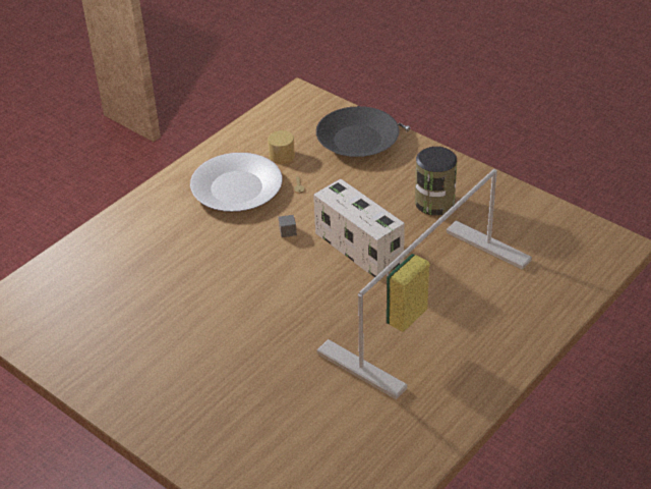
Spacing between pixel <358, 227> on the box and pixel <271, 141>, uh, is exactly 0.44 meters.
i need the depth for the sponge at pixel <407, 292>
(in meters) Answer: 2.26
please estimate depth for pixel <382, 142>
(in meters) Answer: 2.88
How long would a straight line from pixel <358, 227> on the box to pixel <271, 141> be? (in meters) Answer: 0.44
